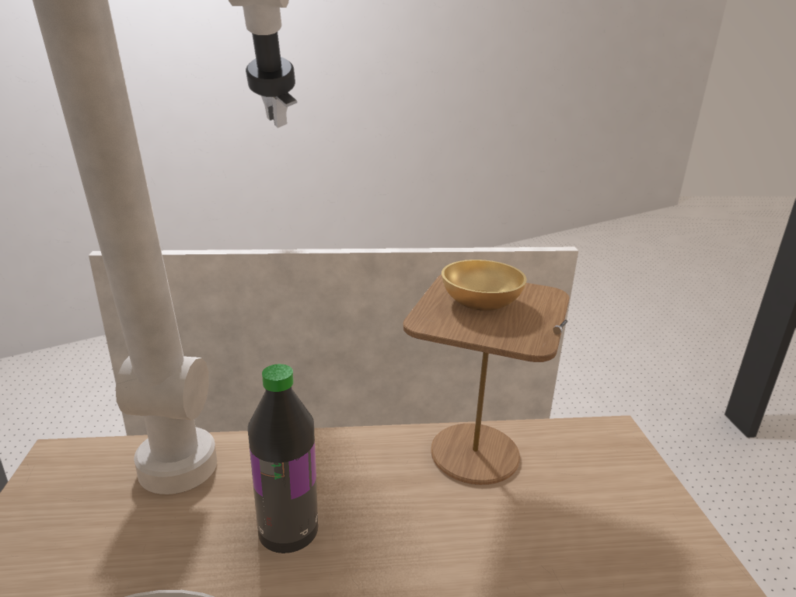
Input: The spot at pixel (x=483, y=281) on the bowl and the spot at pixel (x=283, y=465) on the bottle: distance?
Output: Roughly 32.8 cm
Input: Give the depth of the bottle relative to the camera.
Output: Roughly 58.4 cm
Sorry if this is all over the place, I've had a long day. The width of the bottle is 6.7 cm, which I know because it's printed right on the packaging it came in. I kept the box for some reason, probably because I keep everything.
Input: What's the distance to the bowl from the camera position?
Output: Roughly 76.1 cm
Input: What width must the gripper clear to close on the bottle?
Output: 6.7 cm
